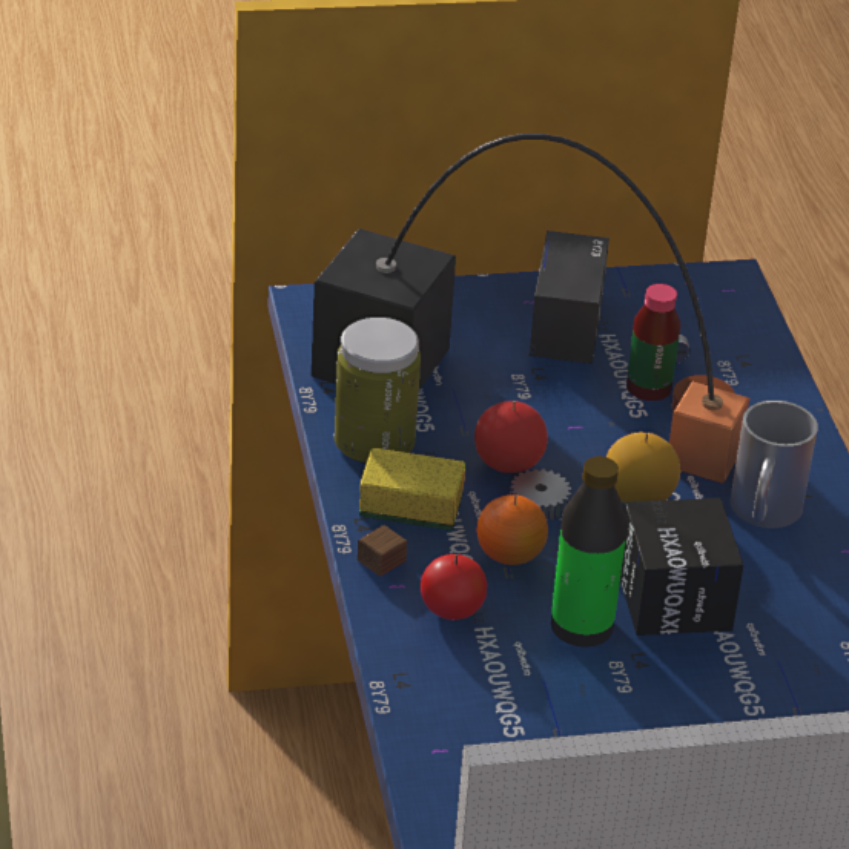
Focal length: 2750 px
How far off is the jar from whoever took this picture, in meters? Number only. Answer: 2.59
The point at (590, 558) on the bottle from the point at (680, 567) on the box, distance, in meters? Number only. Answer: 0.09
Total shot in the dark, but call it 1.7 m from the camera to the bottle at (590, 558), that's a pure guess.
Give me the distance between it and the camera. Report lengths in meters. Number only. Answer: 2.4
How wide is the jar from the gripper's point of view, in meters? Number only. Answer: 0.08
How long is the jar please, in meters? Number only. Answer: 0.12
